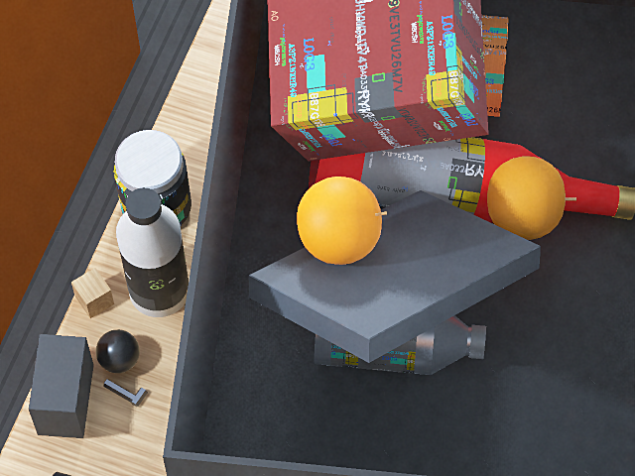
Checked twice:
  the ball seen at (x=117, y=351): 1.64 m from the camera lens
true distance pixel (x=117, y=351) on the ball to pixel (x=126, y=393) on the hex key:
0.04 m
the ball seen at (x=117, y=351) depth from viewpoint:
1.64 m
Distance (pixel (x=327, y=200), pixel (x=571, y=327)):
0.26 m
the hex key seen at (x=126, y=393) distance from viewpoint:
1.65 m
